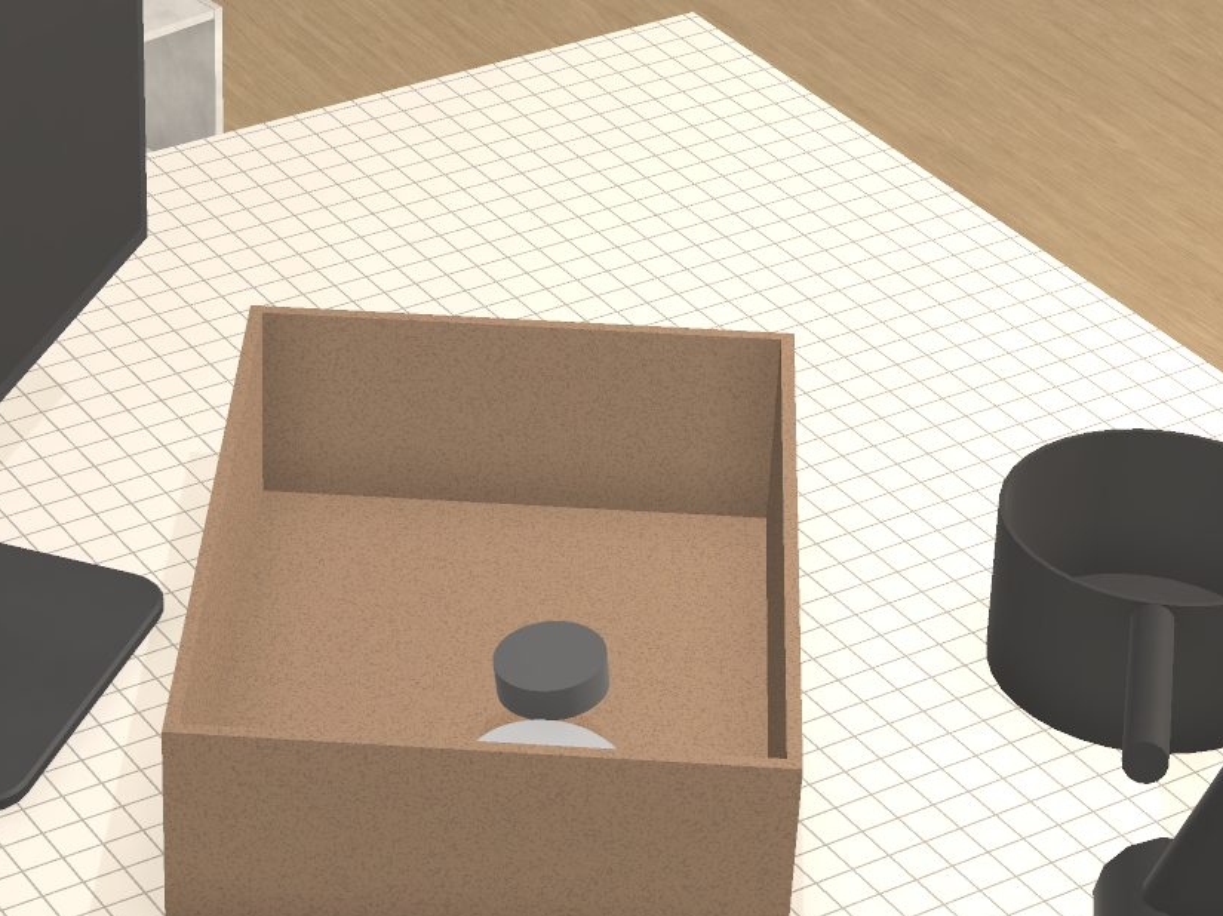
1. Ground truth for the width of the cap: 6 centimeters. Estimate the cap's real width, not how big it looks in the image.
6 centimeters.
